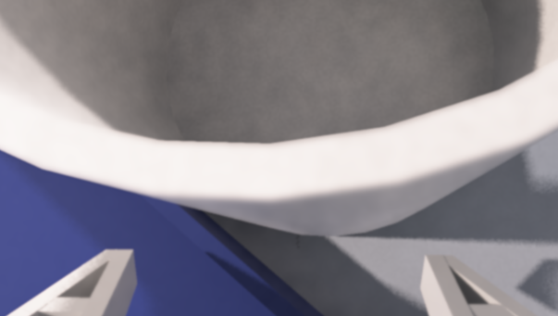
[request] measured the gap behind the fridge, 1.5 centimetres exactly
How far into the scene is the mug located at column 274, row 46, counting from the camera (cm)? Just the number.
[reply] 12
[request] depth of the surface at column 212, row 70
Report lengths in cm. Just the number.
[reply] 12.1
